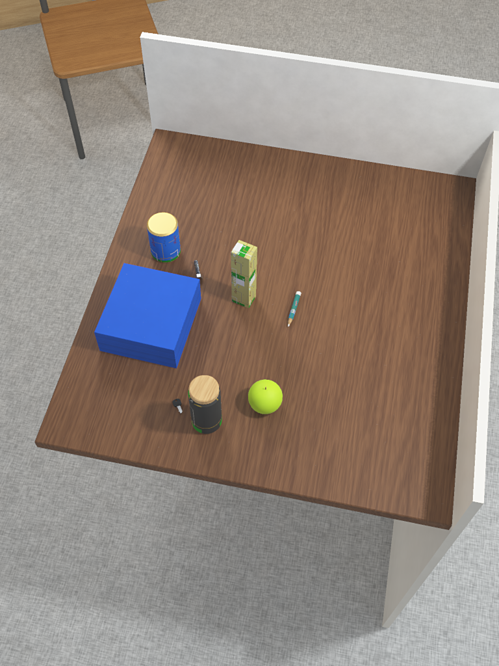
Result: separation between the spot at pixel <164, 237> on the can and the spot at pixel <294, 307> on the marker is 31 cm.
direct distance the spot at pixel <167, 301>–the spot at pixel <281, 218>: 38 cm
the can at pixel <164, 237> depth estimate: 163 cm
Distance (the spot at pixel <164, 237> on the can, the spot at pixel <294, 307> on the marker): 31 cm
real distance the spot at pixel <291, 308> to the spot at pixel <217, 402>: 33 cm
